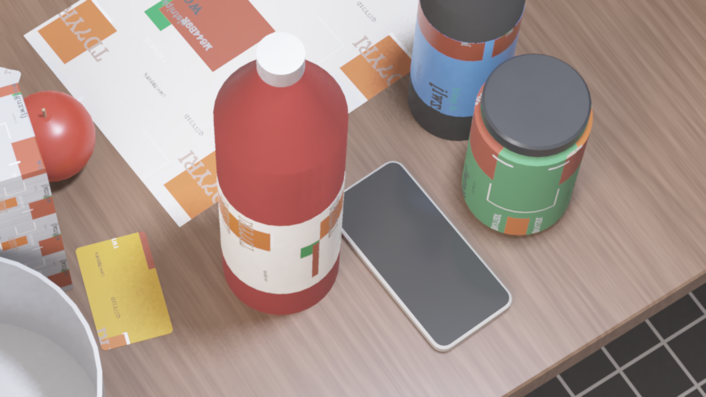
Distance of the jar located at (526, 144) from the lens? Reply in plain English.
About 1.4 metres.
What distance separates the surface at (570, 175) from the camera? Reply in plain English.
Looks like 1.5 metres.
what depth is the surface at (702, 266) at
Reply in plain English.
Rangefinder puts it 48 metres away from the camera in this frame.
48 metres can't be right. It looks like about 1.5 metres.
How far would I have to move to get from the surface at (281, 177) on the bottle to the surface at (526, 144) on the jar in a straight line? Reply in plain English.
About 0.2 metres, straight-line.
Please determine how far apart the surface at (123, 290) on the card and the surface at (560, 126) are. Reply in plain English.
I get 0.3 metres.
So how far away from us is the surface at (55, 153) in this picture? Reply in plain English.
1.5 metres, roughly.
